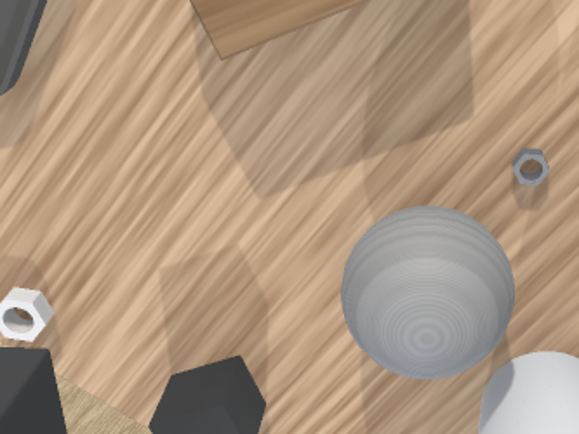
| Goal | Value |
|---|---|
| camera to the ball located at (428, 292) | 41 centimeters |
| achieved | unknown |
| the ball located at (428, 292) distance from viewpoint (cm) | 32.2 |
